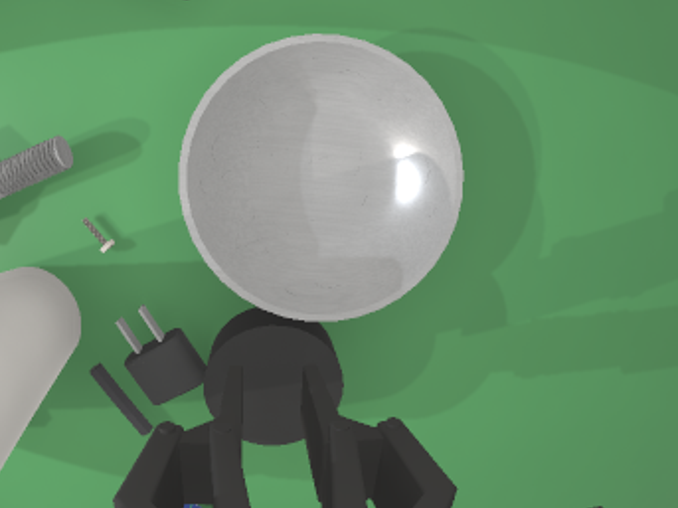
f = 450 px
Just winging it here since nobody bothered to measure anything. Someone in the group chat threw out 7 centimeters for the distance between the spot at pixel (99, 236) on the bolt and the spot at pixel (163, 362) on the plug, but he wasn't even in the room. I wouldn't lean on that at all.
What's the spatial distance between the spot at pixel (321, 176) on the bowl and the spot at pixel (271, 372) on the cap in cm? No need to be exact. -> Around 8 centimeters, point to point.
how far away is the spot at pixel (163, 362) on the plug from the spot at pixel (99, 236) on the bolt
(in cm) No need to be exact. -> My estimate is 6 centimeters.
